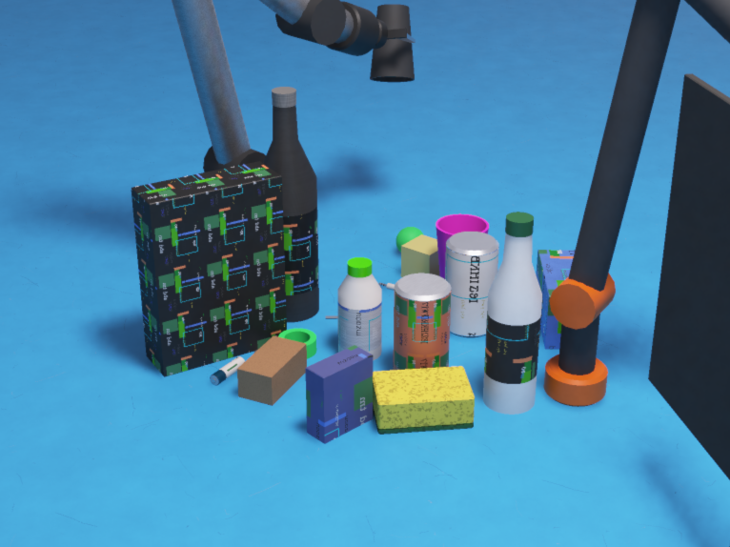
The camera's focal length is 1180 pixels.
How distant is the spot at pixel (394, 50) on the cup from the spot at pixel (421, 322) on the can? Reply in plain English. From the spot at pixel (421, 322) on the can to the spot at pixel (394, 50) on the cup it is 0.5m.
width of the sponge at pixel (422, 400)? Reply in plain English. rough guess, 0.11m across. The true width of the sponge at pixel (422, 400) is 0.07m.
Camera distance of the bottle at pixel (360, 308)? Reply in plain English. The distance between the lens and the bottle at pixel (360, 308) is 1.41m.
